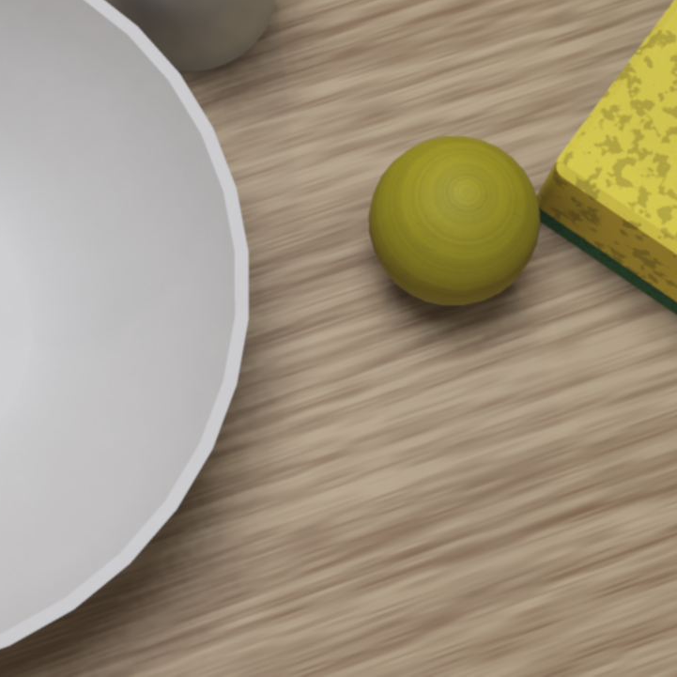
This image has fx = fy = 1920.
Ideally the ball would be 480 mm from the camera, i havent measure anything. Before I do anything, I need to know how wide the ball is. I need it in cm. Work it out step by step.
Distance from the camera ~ 44.5 cm
Edges: (369, 220), (539, 220)
Size in pixels = 539 - 369 = 170 px
Physical size = distance from the camera * size in pixels / focal length = 44.5 * 170 / 1920 = 3.9 cm
